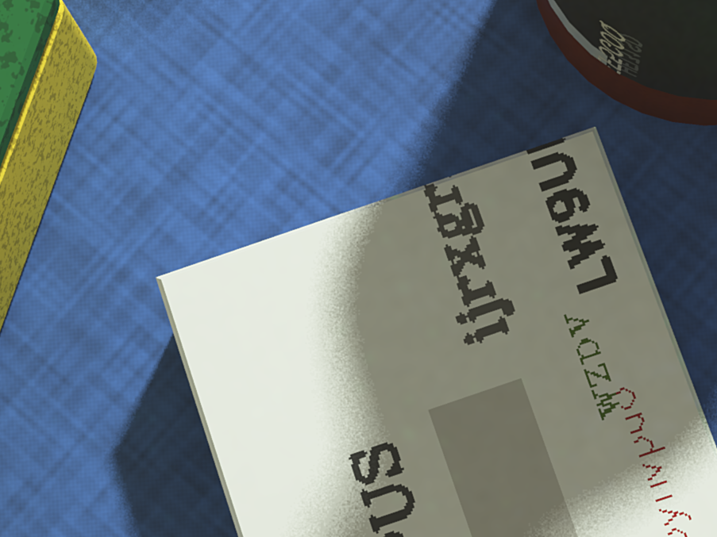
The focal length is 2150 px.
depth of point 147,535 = 35 cm
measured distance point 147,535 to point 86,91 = 7.6 cm
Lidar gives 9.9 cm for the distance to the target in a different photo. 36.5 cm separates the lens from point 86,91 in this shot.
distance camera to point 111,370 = 35.7 cm
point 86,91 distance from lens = 36.5 cm
